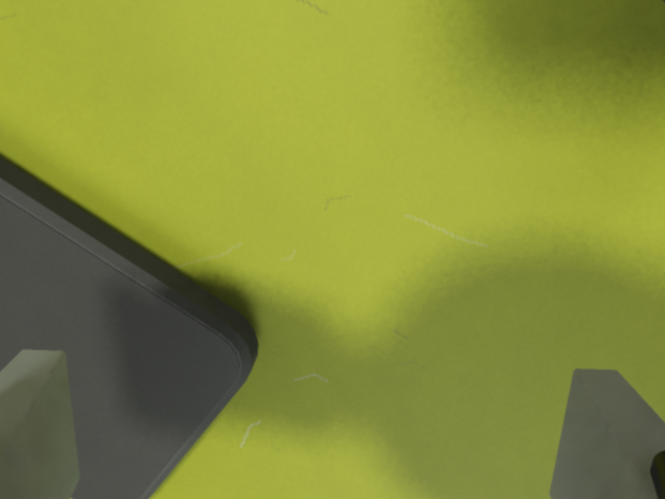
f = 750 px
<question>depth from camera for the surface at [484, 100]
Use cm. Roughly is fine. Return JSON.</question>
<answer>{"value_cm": 12}</answer>
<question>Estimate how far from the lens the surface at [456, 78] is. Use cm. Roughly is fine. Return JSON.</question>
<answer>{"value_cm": 12}</answer>
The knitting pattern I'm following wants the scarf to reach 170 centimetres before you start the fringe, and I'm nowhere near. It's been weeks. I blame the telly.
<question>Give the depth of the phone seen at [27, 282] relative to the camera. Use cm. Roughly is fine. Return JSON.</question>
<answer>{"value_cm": 14}</answer>
